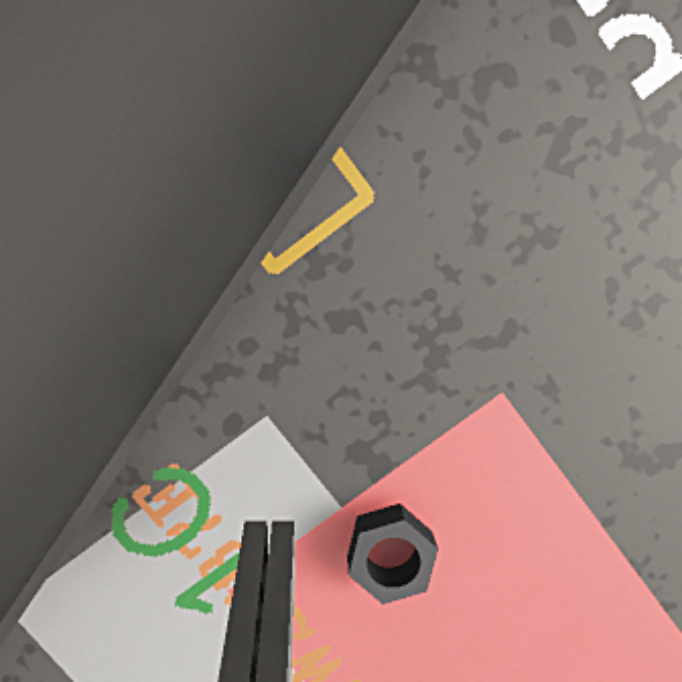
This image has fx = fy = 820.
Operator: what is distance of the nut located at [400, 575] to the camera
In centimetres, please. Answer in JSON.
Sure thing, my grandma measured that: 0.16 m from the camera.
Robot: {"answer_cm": 16}
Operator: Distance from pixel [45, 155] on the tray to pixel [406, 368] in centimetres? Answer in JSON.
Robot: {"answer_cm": 7.6}
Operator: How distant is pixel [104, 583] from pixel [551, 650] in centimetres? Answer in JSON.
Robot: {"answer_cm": 9.1}
